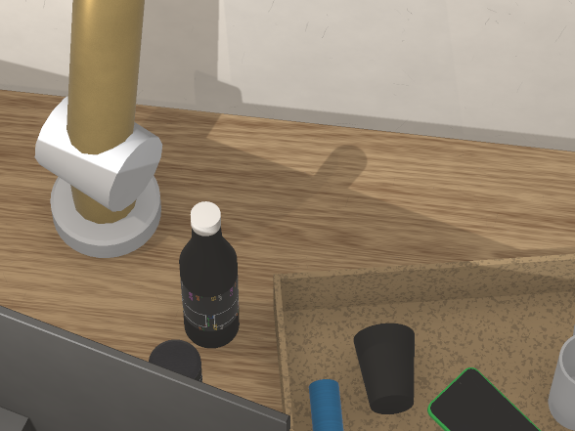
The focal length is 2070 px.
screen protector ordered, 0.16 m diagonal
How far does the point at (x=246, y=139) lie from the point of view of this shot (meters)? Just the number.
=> 2.37
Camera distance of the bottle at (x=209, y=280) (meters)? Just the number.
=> 2.11
